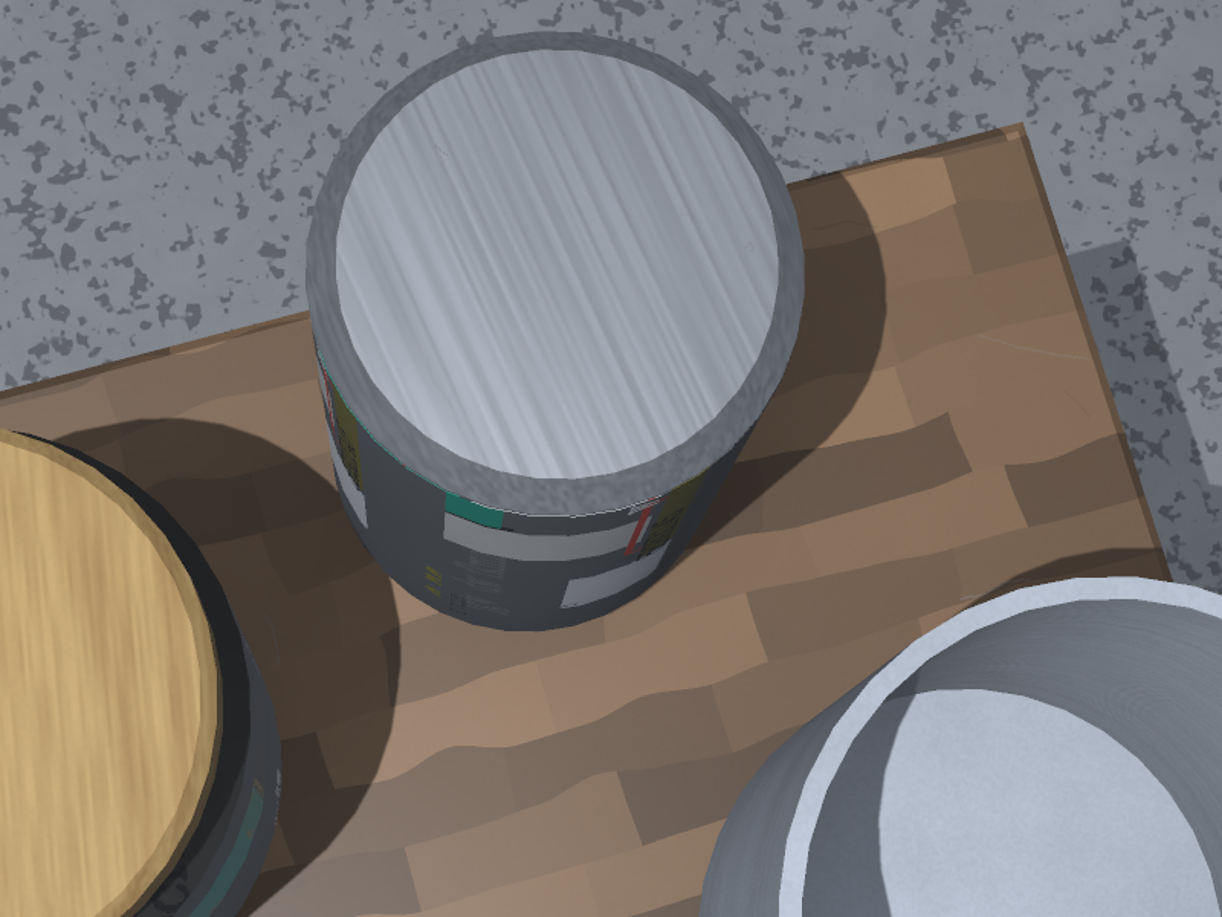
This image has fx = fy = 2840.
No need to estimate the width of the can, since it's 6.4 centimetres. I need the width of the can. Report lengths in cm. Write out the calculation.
Physical span ≈ 6.4 cm (given)
There's nothing to calculate: the width is 6.4 cm.
